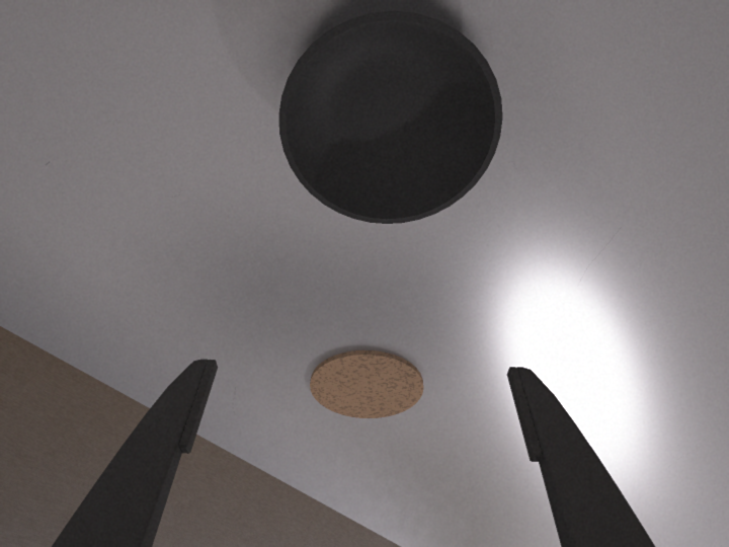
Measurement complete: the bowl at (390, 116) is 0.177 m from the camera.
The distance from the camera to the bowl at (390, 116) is 0.177 m.
